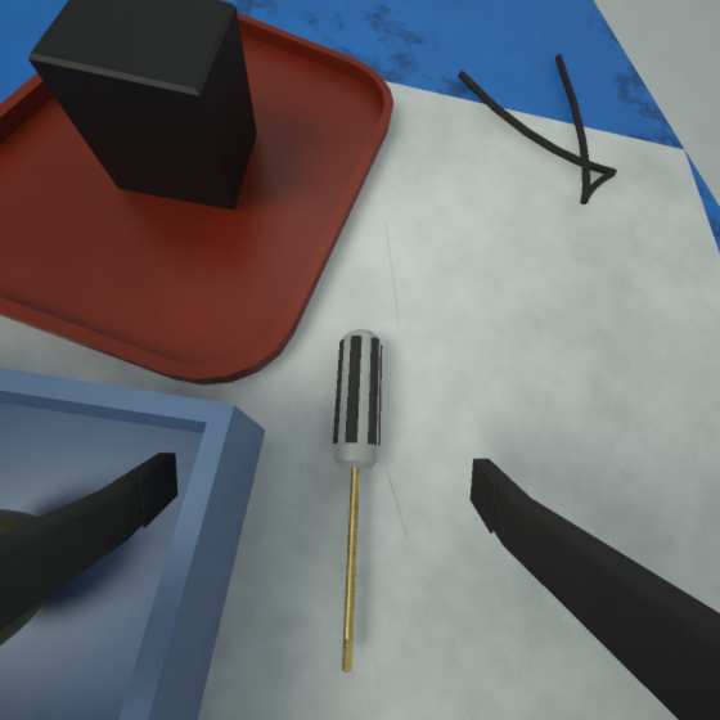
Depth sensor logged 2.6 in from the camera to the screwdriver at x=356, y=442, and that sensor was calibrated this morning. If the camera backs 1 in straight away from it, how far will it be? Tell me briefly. That would be 3.6 in.
